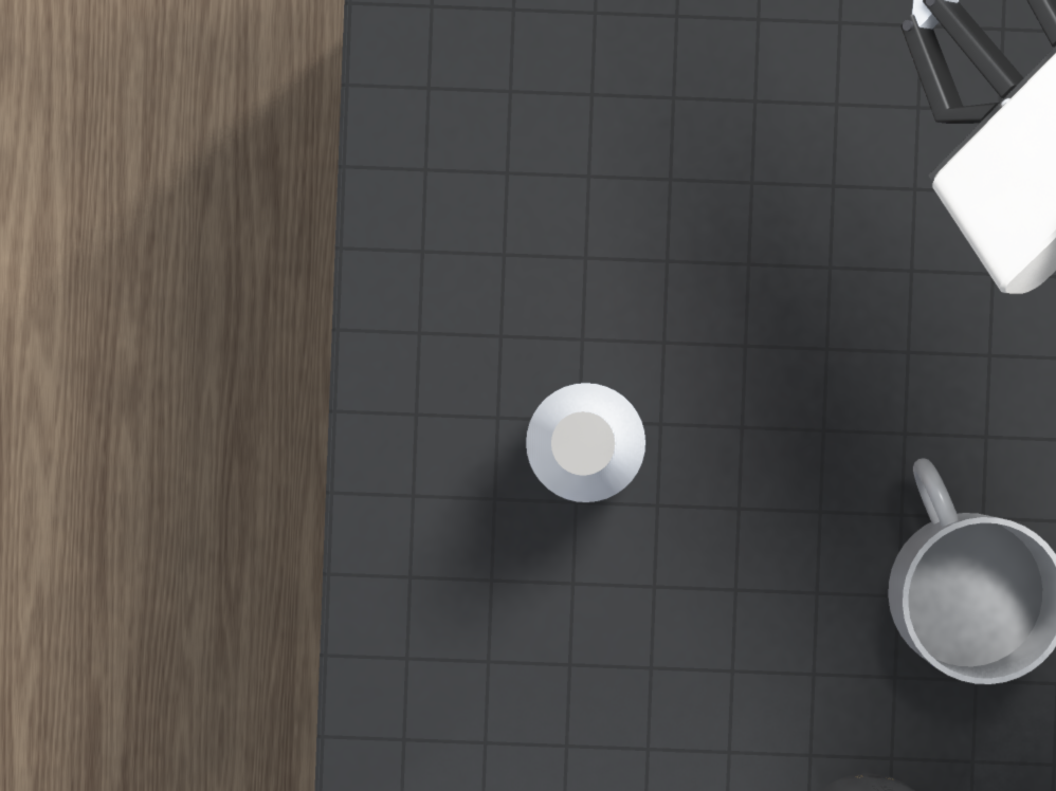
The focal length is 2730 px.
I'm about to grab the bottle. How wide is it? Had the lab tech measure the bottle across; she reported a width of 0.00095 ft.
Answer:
0.00095 ft can't be right. It looks like about 0.2 ft.
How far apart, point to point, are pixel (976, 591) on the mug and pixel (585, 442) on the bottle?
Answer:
About 1.1 ft.
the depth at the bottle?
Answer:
About 4.2 ft.
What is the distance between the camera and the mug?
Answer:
About 5 ft.
